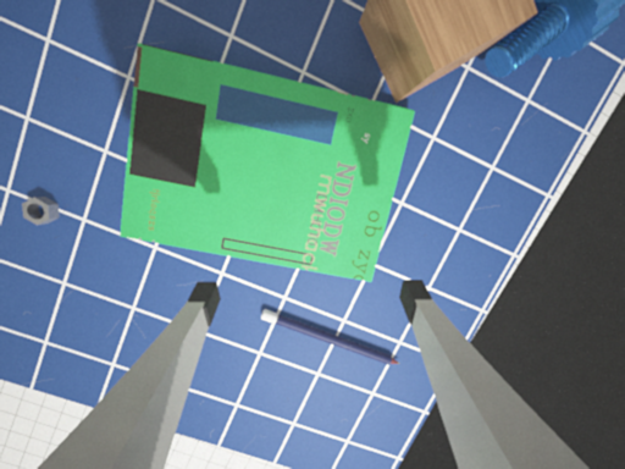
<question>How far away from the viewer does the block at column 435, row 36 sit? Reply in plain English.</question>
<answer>Measured from the camera, the block at column 435, row 36 is 13.6 cm away.</answer>
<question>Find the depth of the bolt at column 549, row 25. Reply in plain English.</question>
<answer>In camera coordinates, the bolt at column 549, row 25 has a depth of 16 cm.</answer>
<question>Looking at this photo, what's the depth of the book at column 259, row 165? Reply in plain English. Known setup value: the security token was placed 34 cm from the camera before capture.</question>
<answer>Relative to the camera, the book at column 259, row 165 sits at a depth of 18.5 cm.</answer>
